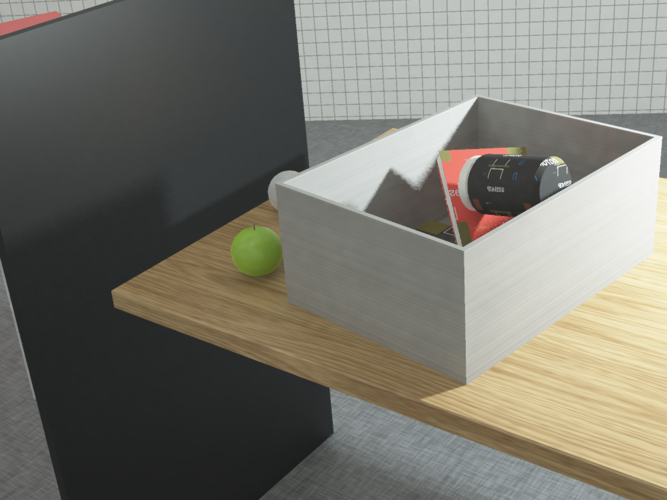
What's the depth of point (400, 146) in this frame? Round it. About 140 centimetres.
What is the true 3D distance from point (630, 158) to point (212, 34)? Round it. About 81 centimetres.
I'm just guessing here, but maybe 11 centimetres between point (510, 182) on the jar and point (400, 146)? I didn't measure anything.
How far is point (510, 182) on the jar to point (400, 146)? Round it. About 21 centimetres.
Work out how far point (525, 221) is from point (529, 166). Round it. About 12 centimetres.
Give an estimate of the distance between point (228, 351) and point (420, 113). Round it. About 241 centimetres.
